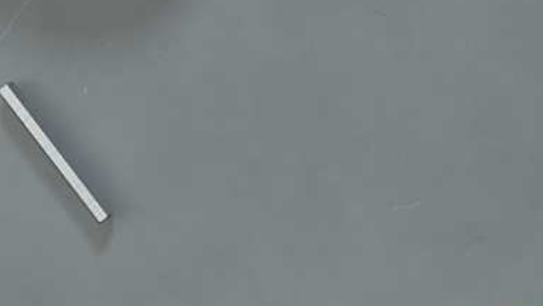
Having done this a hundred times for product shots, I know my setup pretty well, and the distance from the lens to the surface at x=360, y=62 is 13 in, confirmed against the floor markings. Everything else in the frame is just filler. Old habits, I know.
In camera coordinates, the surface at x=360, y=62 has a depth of 13 in.
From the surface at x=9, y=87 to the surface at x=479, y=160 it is 7 in.
